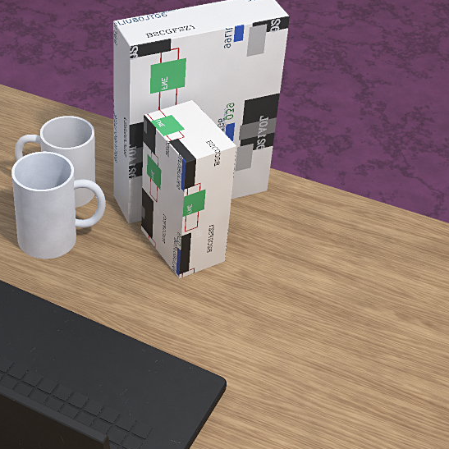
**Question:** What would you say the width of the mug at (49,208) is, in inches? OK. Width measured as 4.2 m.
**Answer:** 4.2 m can't be right. It looks like about 4.2 inches.

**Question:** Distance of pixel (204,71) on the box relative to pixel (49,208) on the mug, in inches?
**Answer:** 9.4 inches

